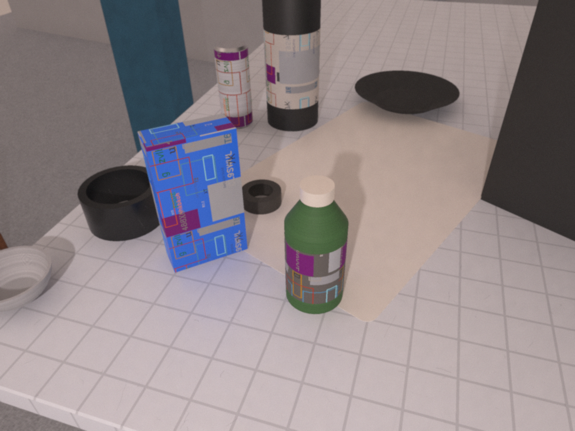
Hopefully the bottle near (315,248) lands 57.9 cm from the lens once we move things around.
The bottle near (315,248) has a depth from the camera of 39.6 cm.
